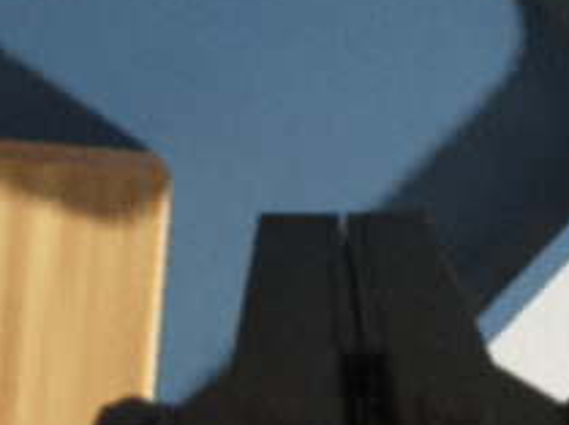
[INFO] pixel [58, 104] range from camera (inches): 7
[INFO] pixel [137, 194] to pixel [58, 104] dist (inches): 2.2
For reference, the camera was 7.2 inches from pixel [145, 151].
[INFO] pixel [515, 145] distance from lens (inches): 8
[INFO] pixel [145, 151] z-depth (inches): 7.2
